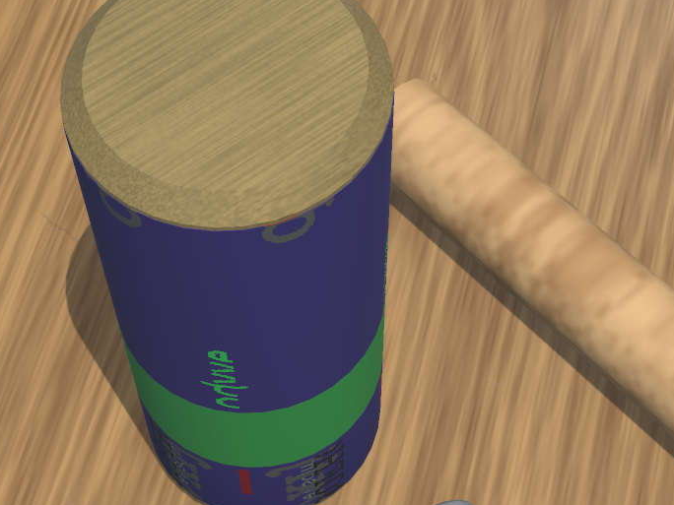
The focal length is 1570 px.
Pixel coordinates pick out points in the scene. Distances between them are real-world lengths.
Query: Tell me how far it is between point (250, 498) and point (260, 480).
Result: Just about 1.1 centimetres.
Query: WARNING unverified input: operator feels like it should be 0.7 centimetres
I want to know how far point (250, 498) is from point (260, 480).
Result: Somewhere around 1.1 centimetres.
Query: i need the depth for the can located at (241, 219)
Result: Looks like 23.6 centimetres.
